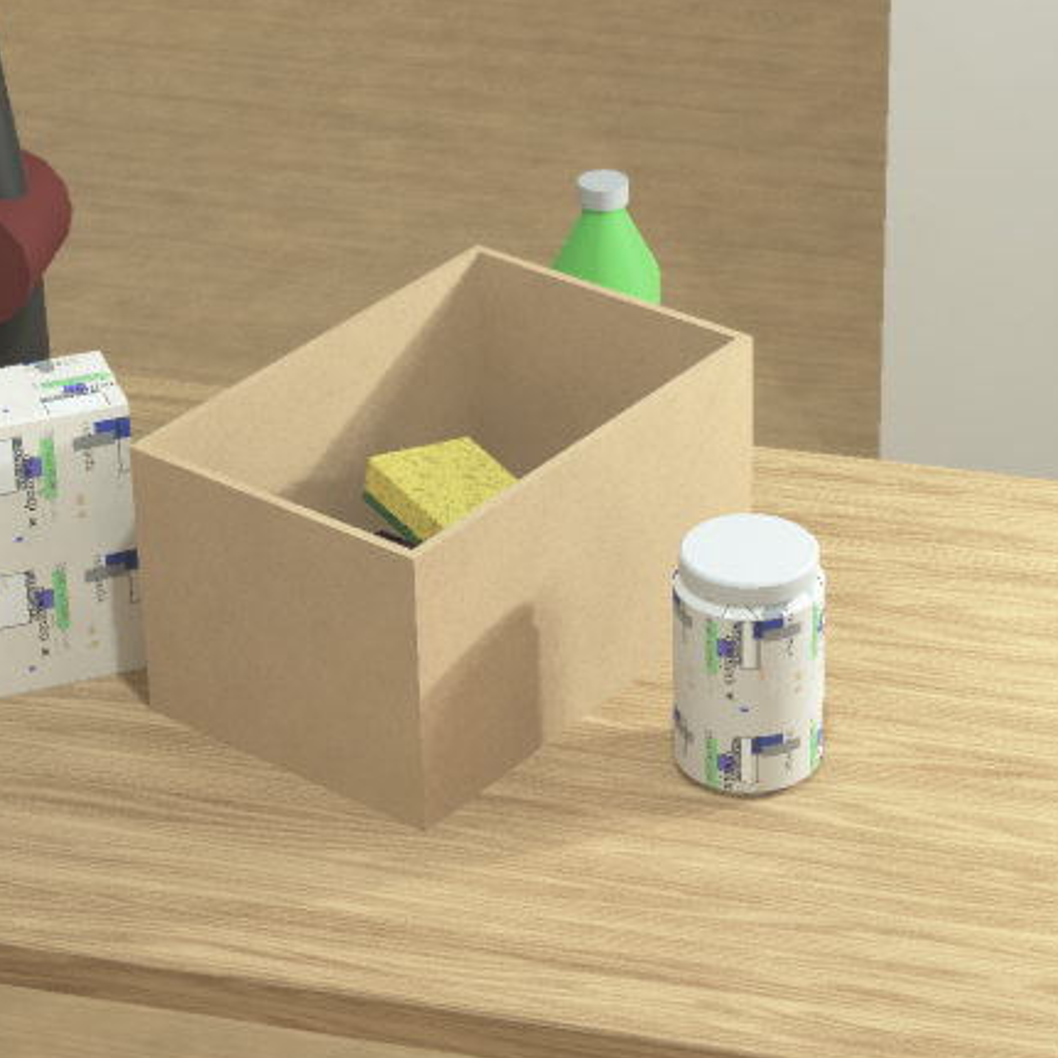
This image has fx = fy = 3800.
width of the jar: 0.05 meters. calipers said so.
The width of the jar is 0.05 meters.
